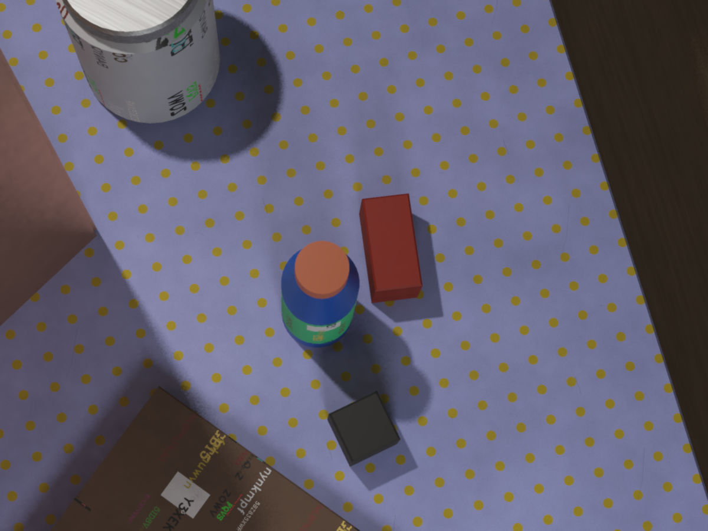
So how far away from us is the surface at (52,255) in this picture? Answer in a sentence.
The range from the camera to the surface at (52,255) is 85.7 cm.
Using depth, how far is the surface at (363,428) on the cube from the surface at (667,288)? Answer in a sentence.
A straight line from the surface at (363,428) on the cube to the surface at (667,288) would be 80.8 cm long.
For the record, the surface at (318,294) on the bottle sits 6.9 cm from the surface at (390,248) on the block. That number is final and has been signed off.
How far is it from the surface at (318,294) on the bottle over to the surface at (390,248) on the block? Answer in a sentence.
A straight line from the surface at (318,294) on the bottle to the surface at (390,248) on the block would be 6.9 cm long.
